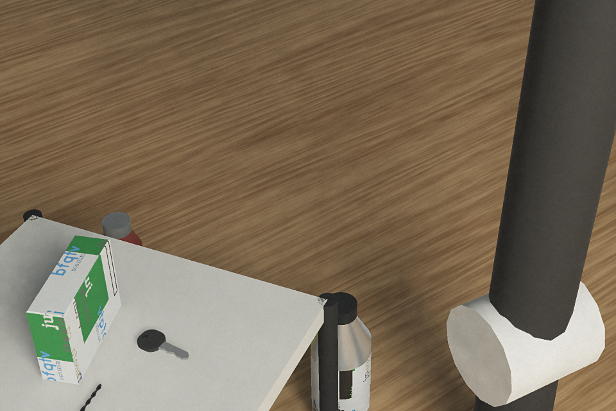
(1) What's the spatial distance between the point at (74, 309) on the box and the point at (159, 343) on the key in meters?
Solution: 0.082m
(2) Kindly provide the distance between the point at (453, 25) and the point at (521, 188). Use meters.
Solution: 0.996m
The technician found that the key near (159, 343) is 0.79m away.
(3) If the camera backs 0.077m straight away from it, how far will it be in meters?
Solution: 0.867m
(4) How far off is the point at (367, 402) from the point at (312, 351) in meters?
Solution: 0.085m
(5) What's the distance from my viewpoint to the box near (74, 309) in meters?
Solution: 0.737m
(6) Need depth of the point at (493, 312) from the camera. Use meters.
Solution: 0.801m
